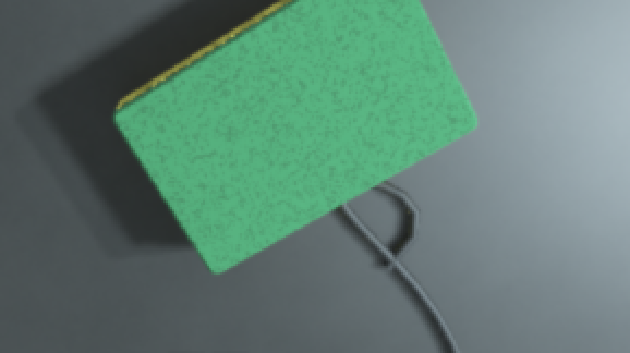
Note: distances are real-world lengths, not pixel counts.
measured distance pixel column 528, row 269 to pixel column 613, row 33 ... 8 cm
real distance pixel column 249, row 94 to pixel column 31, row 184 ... 9 cm
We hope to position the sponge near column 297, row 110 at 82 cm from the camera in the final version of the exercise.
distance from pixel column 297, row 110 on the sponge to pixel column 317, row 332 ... 9 cm
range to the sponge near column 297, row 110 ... 23 cm
